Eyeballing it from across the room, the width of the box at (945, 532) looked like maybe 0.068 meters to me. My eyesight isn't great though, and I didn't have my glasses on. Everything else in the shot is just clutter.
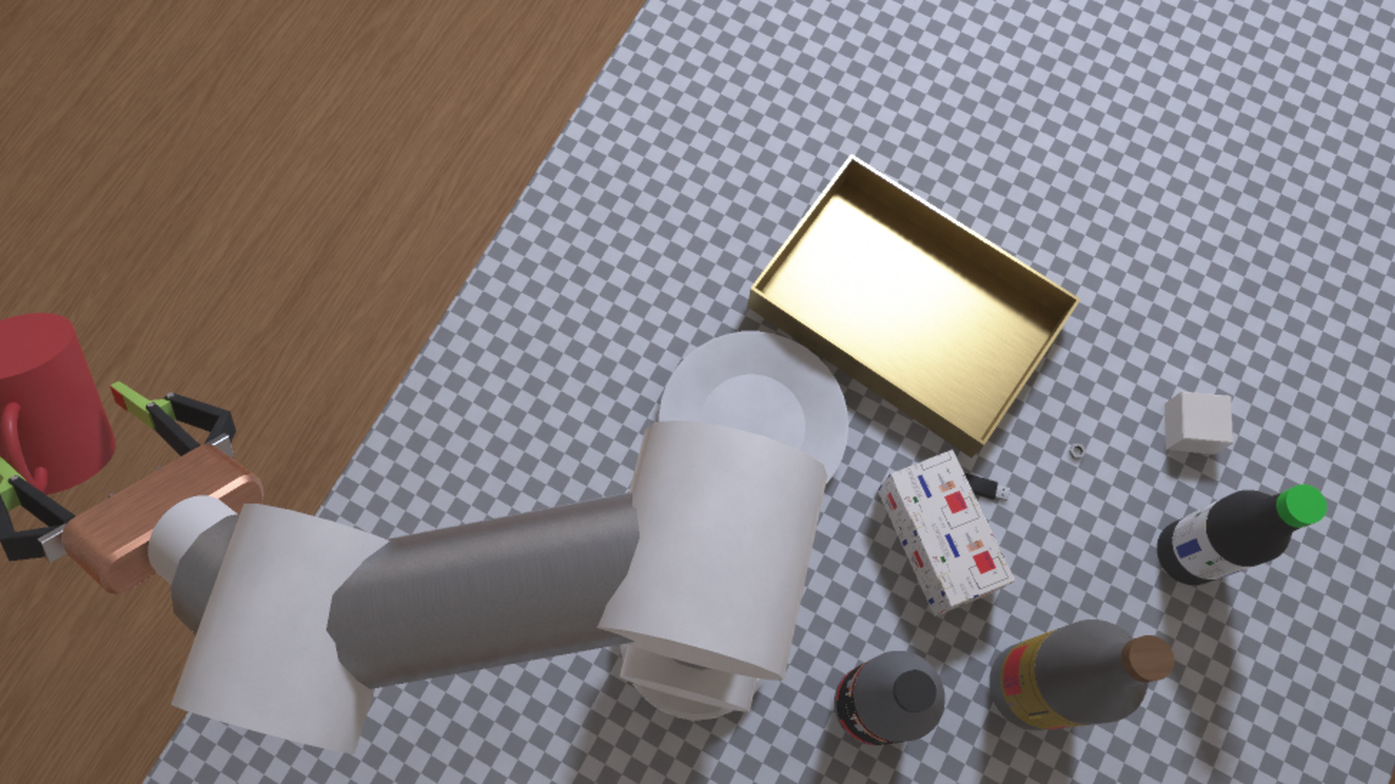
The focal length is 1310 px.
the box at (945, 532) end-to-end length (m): 0.125
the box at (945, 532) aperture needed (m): 0.077
